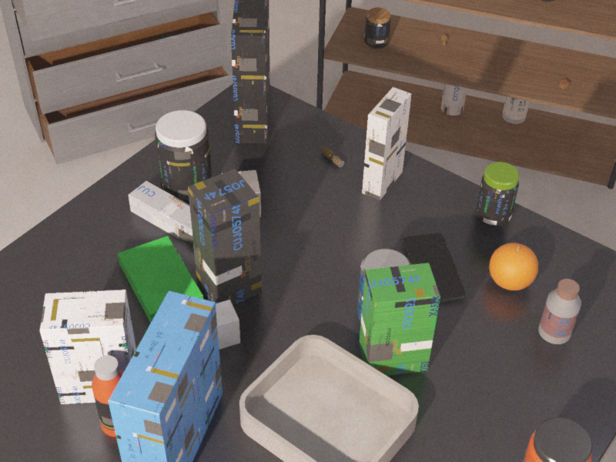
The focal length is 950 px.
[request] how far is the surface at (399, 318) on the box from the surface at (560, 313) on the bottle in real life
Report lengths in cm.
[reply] 25.6 centimetres
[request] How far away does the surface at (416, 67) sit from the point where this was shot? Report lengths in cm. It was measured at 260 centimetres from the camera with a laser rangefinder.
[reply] 260 centimetres
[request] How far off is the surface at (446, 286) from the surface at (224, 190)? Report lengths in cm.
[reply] 39.1 centimetres
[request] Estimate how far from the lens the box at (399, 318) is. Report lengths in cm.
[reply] 128.7 centimetres
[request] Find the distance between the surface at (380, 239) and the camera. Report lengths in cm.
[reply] 157.2 centimetres
